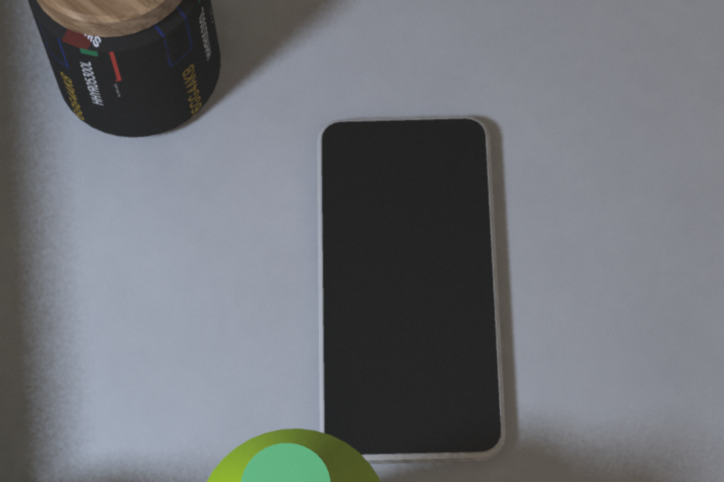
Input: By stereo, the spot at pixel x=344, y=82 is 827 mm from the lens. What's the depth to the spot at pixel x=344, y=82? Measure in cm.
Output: 82.7 centimeters.
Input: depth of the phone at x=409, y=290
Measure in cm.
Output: 77.5 centimeters.
